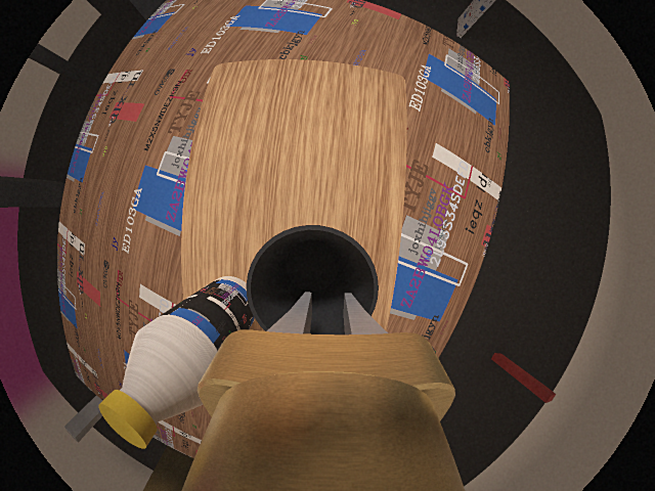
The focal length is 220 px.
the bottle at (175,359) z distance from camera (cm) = 8.7
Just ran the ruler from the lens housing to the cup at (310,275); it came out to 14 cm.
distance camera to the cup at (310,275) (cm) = 14
